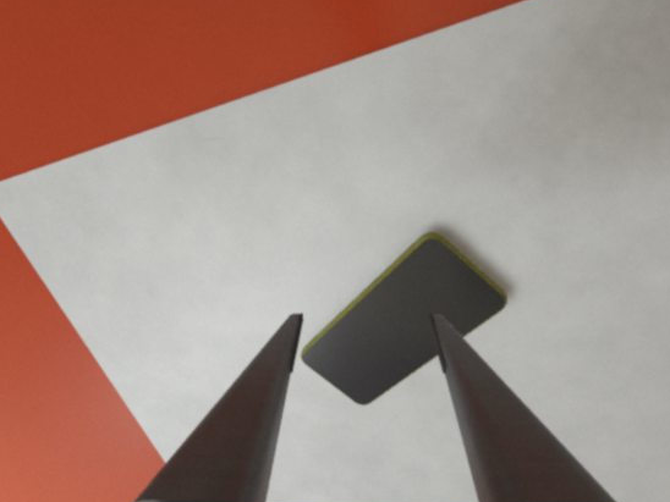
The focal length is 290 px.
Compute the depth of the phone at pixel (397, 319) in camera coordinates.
About 213 millimetres from the camera.
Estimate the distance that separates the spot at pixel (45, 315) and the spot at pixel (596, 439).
~512 millimetres
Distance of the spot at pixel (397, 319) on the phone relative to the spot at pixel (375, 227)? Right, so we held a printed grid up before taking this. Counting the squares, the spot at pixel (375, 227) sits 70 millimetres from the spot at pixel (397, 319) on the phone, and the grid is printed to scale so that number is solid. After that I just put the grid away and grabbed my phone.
I get 70 millimetres.
